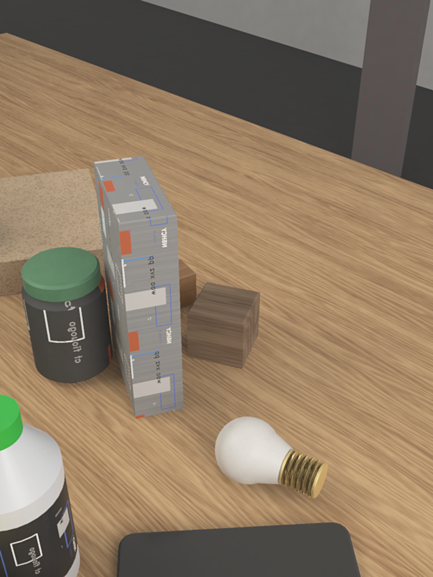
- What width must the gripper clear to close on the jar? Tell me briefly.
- Roughly 6.4 cm.
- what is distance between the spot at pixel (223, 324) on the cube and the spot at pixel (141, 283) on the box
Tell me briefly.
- I'd say 11.7 cm.
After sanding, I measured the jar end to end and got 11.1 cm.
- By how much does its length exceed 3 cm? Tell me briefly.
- That comes to 8.1 cm.
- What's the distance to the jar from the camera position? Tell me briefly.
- The camera is 52.7 cm from the jar.
